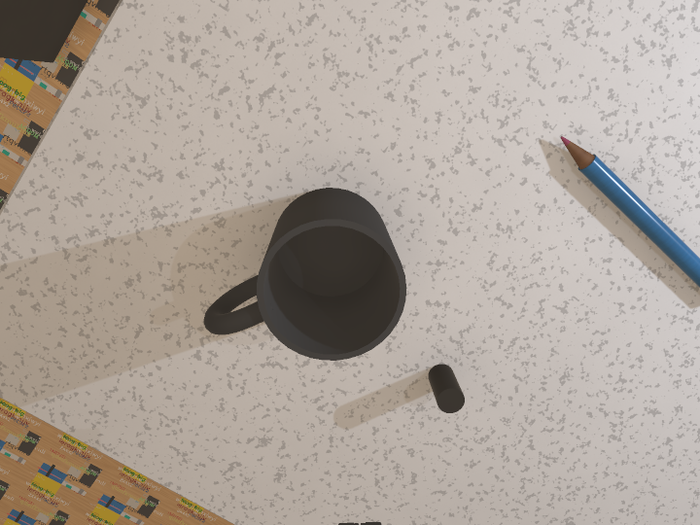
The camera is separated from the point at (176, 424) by 14.3 inches.
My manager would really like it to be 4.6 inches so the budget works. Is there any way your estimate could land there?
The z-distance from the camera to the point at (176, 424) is 14.3 inches.
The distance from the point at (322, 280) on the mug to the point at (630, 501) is 10.4 inches.
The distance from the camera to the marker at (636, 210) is 12.7 inches.
